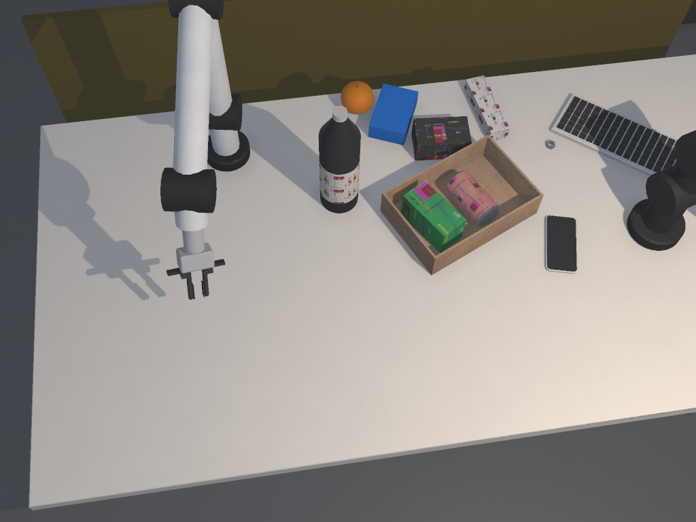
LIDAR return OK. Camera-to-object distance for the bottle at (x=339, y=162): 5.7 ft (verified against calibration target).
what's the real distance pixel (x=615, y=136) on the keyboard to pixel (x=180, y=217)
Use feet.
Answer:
I get 3.6 ft.
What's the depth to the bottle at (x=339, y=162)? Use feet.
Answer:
According to the information above, 5.7 ft.
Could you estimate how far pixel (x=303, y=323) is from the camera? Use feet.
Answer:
That's 5.8 ft.
